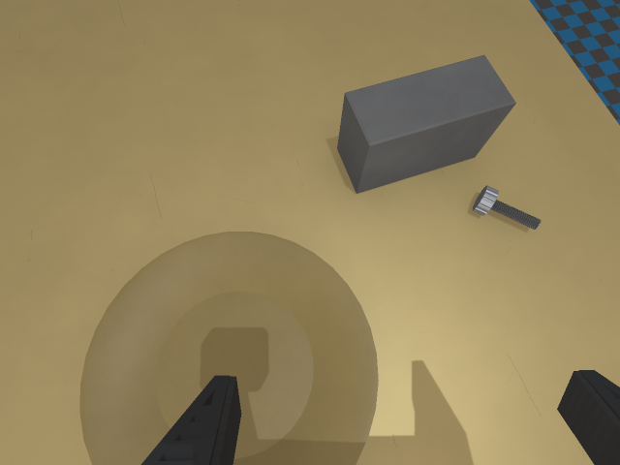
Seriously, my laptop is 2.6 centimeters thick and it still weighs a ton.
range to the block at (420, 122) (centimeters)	21.9
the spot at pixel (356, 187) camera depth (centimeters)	26.4
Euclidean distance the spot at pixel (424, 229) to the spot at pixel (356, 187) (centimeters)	5.5
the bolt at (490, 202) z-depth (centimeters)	25.1
